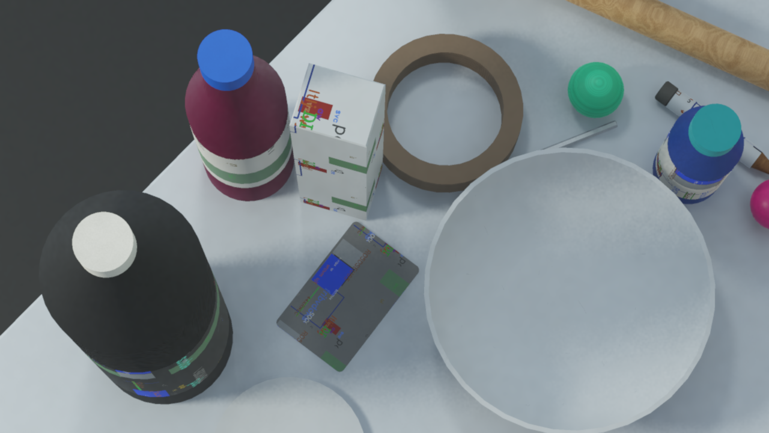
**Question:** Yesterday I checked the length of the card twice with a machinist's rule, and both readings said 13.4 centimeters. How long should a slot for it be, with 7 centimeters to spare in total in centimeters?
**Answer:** That would be 20.4 centimeters.

